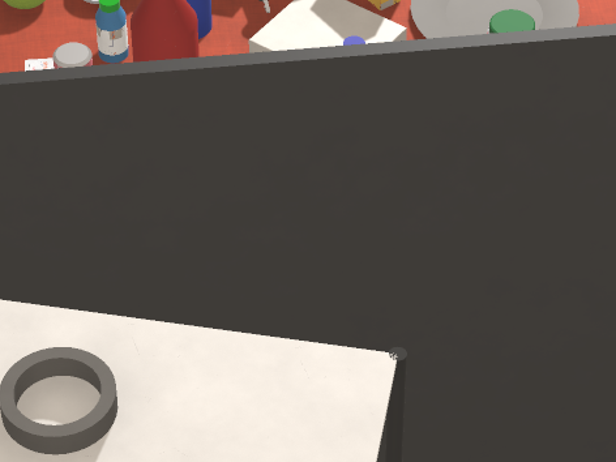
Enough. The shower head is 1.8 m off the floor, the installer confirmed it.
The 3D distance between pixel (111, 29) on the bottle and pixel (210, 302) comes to 0.53 m.
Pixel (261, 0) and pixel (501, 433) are 0.74 m apart.
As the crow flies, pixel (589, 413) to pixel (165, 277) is 0.66 m.
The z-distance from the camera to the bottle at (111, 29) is 3.13 m.
